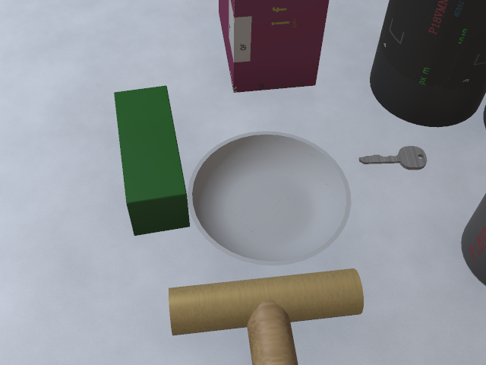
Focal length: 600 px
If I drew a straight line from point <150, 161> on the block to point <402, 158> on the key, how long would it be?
7.1 in.
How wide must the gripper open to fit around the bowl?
4.1 in.
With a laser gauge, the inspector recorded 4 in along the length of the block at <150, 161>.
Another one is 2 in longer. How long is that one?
6 in.
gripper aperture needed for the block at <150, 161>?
1.4 in.
